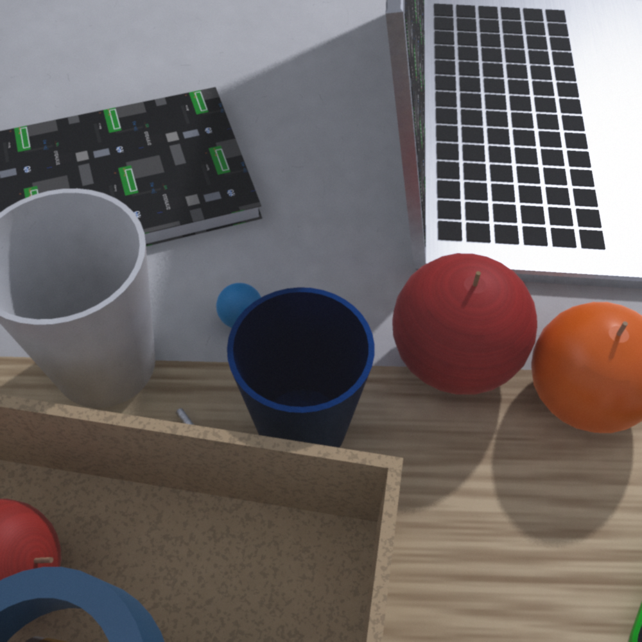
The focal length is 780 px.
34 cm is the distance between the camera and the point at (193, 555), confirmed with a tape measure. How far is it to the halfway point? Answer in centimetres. 17 cm
